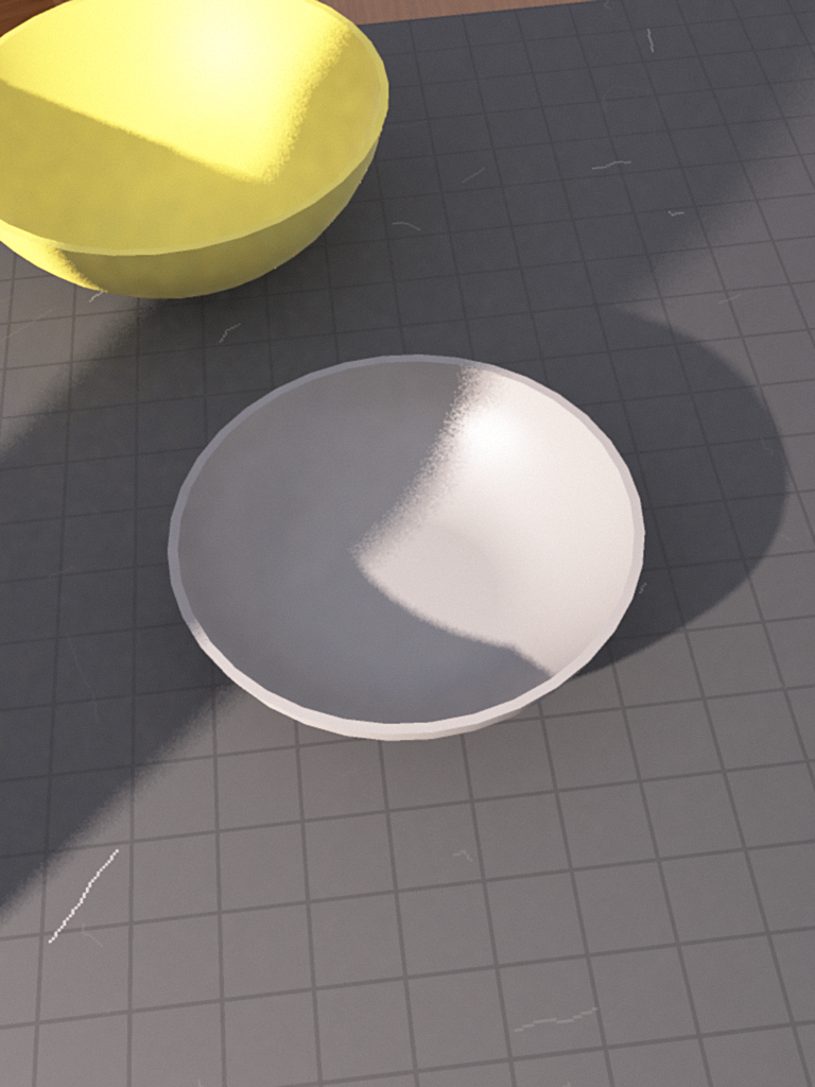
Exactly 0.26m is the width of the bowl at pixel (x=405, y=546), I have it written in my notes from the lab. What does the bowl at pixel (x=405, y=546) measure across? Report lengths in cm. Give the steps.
Physical size ~ 26.0 cm (as stated)
So the width is 26.0 cm.
